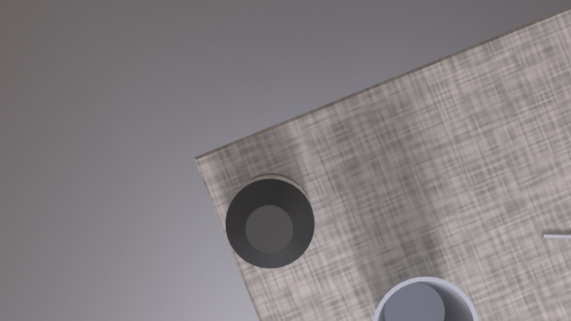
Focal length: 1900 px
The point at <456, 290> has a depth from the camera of 1.251 m.
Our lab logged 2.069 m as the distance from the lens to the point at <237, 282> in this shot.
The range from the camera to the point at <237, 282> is 2.069 m.
